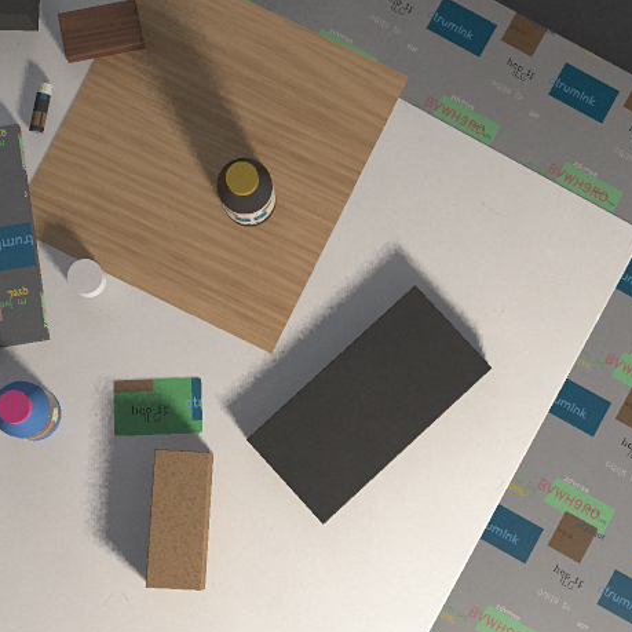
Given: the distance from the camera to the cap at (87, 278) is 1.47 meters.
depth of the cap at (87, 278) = 1.47 meters
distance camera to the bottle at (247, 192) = 1.39 meters
